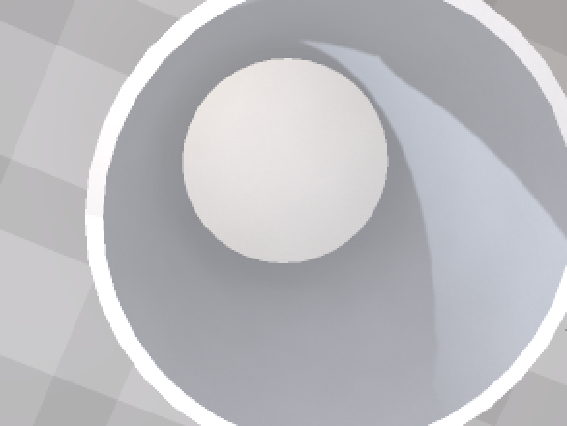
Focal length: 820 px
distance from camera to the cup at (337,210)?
Somewhere near 224 mm.
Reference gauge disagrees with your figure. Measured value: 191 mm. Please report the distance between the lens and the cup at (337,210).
According to the information above, 191 mm.
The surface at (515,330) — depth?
It's 132 mm away.
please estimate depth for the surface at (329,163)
Depth: 189 mm.
